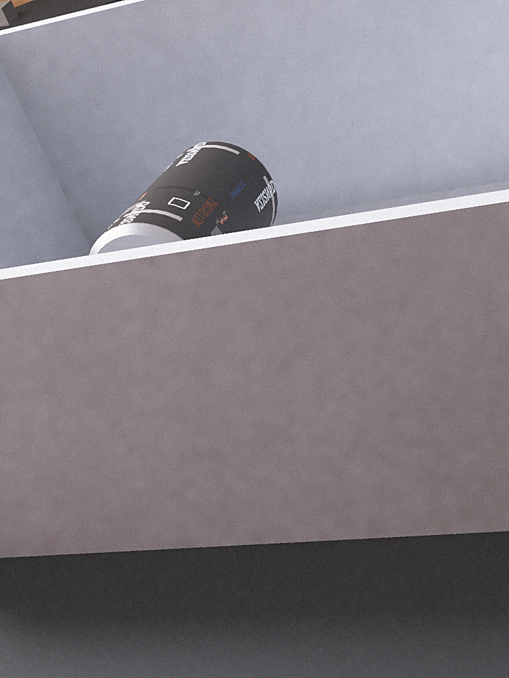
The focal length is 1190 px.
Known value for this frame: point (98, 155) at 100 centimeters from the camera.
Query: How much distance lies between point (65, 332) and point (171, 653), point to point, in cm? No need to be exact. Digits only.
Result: 19
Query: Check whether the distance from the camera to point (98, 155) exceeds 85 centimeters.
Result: Yes.
